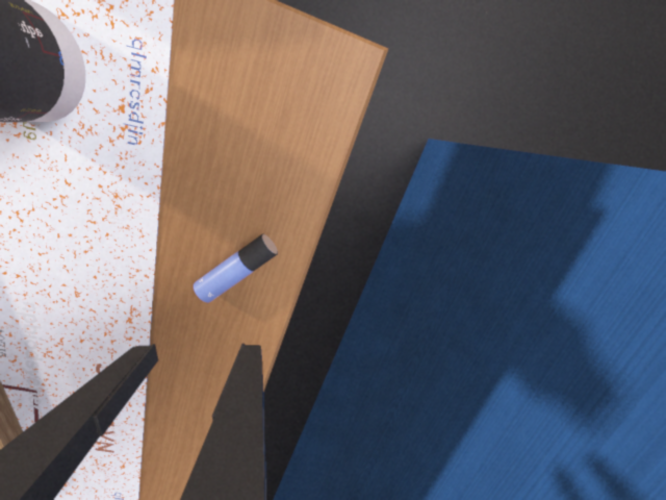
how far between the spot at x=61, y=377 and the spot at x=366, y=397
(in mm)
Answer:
541 mm
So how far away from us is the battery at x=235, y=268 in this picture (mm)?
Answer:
189 mm
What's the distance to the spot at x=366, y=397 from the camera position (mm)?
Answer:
667 mm
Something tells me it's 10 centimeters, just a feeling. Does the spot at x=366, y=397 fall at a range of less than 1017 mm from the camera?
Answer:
Yes
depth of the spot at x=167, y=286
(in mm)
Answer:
207 mm
